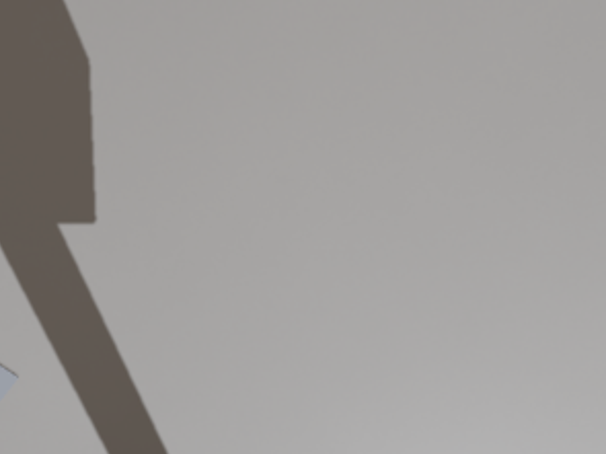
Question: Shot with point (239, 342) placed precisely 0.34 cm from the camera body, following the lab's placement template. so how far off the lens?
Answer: I think there's been a mix-up: it looks like 14.9 cm, not 0.34 cm.

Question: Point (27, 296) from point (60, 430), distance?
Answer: About 2.4 cm.

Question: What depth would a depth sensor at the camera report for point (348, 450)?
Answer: About 15.6 cm.

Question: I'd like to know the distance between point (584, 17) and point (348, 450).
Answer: About 7.6 cm.

